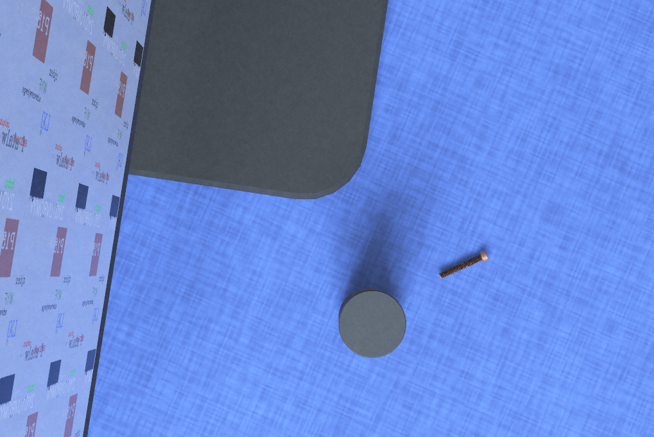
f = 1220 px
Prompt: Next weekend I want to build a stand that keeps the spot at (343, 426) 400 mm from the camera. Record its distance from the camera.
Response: 504 mm.

